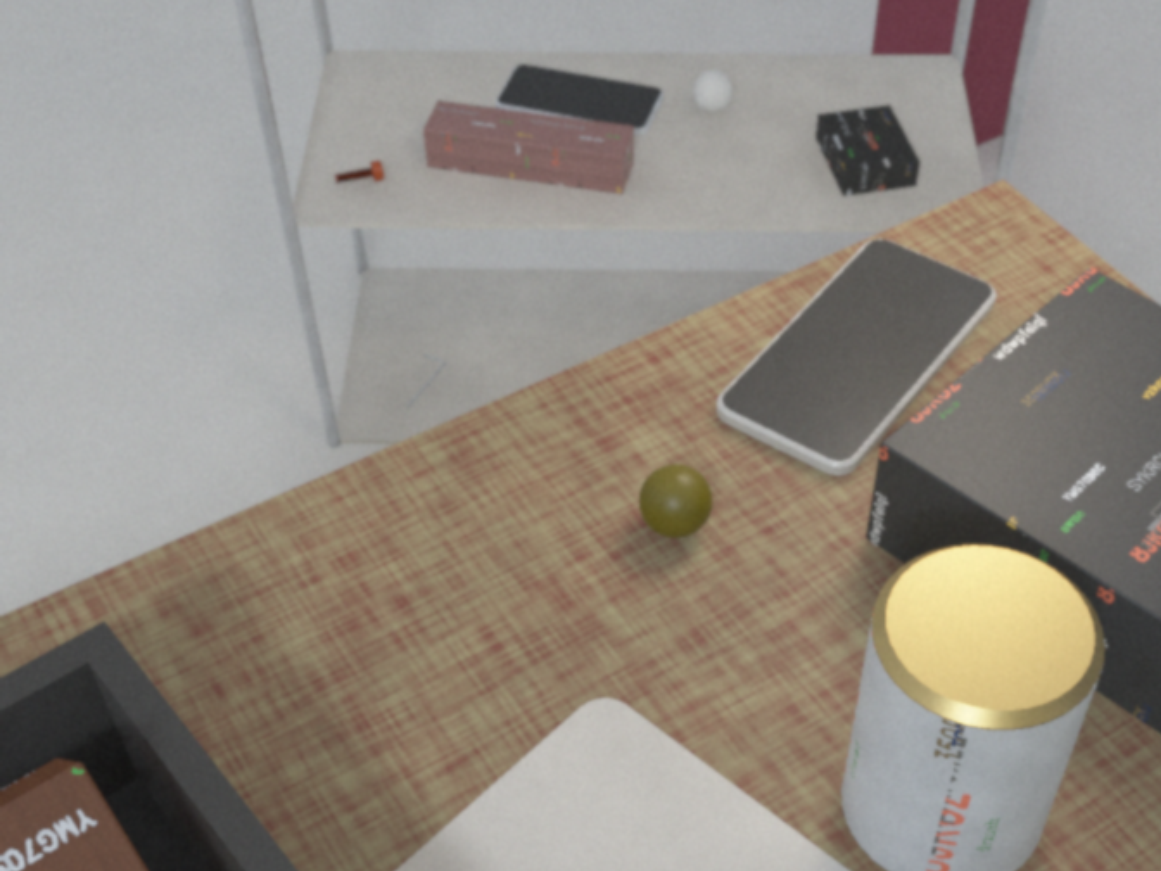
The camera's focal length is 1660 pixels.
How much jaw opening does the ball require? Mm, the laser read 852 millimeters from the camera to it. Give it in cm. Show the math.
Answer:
Depth: about 85.2 cm (as stated)
Opposite edges: (640, 500), (712, 500)
Apparent span = 712 - 640 = 72 px
Actual span = depth * apparent span / focal length = 85.2 * 72 / 1660 = 3.7 cm
